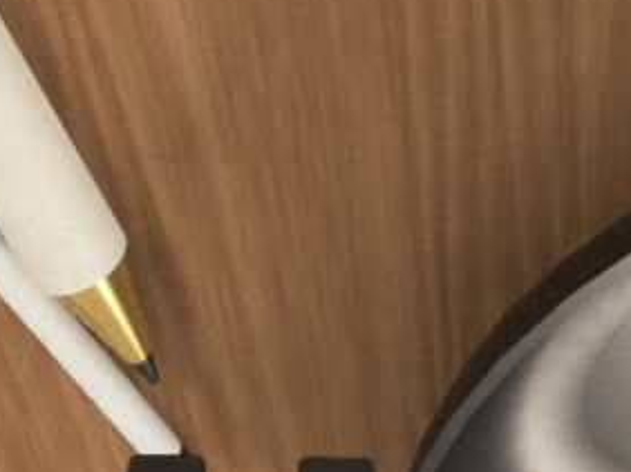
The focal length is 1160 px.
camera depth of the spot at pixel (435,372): 241 mm.
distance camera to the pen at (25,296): 198 mm.
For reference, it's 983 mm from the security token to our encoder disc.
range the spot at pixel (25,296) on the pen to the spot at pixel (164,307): 28 mm.
